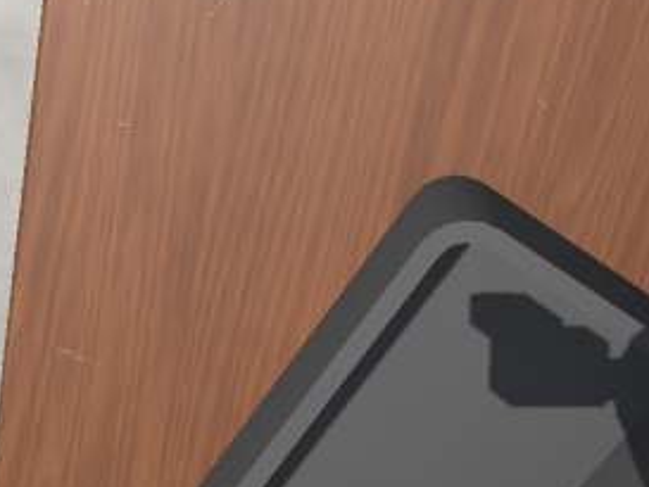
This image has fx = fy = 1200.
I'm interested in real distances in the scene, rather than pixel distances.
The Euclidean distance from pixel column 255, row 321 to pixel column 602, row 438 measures 14.1cm.
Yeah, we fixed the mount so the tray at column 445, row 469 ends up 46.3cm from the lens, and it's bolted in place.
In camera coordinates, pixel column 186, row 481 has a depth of 47cm.
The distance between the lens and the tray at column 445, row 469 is 46.3cm.
